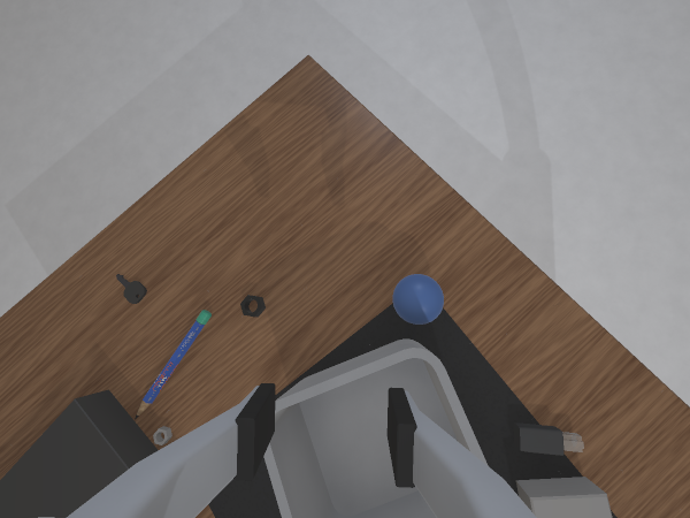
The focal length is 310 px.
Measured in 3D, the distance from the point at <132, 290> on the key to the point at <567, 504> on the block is 41.4 centimetres.
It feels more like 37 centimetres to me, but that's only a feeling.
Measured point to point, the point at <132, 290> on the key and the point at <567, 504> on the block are 41.4 centimetres apart.
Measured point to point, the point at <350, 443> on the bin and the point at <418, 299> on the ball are 13.9 centimetres apart.
